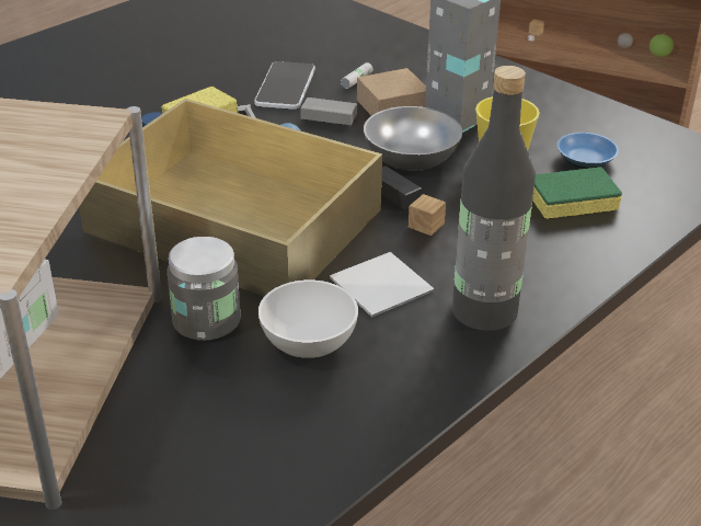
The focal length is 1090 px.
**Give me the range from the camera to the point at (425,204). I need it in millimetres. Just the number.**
1377

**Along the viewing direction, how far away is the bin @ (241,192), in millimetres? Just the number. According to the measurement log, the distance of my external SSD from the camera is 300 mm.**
1453

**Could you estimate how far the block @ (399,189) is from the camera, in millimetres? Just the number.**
1422

